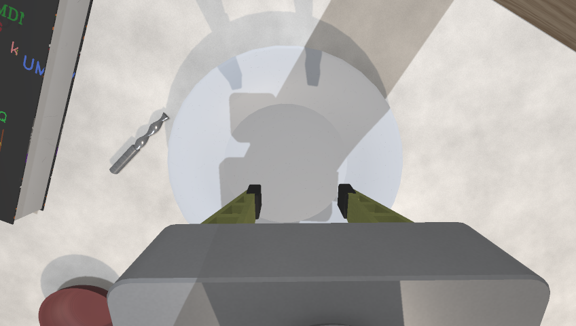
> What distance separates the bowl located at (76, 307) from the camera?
Roughly 28.4cm.
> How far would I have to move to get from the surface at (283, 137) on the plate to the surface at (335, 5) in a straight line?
Roughly 12.4cm.
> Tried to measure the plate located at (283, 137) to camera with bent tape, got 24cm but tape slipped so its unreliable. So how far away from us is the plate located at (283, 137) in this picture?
Roughly 23.5cm.
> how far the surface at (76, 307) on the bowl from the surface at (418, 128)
Roughly 43.2cm.
